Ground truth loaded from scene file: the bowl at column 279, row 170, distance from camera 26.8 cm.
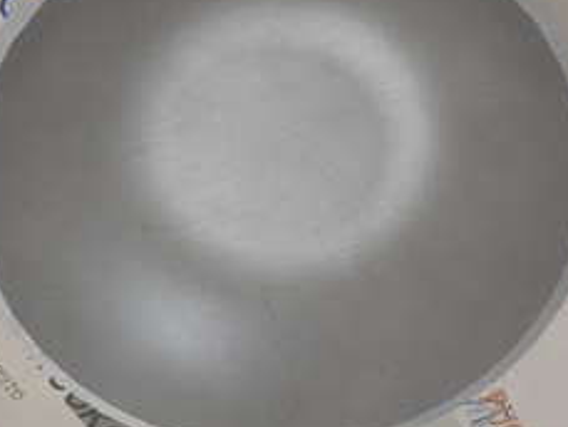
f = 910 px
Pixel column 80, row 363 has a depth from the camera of 25.6 cm.
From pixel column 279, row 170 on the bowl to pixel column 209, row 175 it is 2 cm.
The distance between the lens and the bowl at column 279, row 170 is 26.8 cm.
